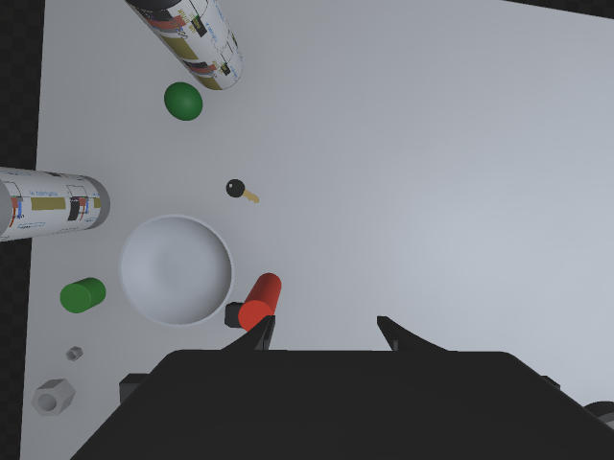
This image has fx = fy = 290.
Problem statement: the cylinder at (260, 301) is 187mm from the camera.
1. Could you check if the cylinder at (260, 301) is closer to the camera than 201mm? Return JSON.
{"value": true}
